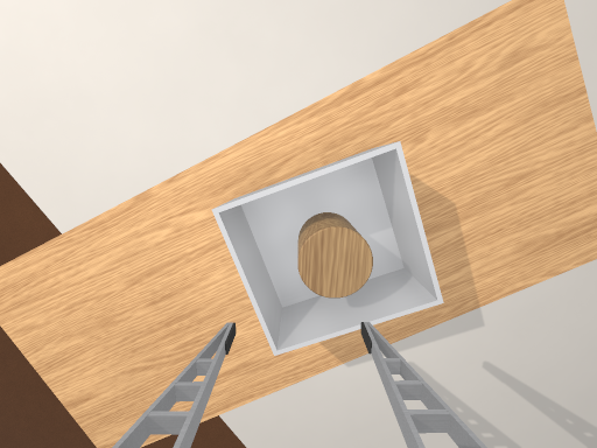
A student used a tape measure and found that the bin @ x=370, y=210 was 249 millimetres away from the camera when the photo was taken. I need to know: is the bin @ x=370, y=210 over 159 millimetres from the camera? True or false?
True
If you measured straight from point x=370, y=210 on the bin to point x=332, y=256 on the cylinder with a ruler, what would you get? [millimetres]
80 millimetres
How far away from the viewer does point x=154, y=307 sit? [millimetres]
274 millimetres
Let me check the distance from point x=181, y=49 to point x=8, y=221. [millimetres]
1565 millimetres
